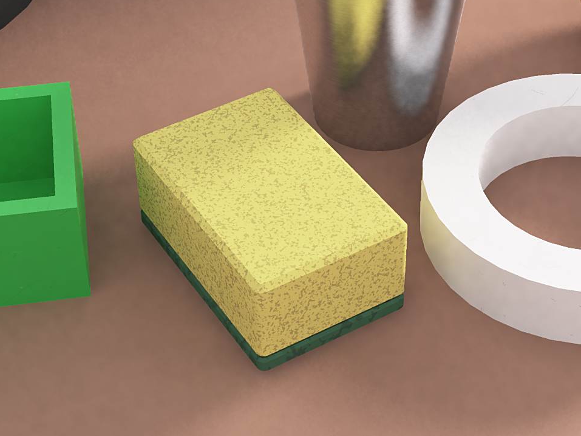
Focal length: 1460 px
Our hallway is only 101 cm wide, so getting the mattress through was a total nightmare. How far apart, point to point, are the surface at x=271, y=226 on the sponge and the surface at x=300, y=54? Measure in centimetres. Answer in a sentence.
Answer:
The segment joining the surface at x=271, y=226 on the sponge and the surface at x=300, y=54 has a length of 15 cm.
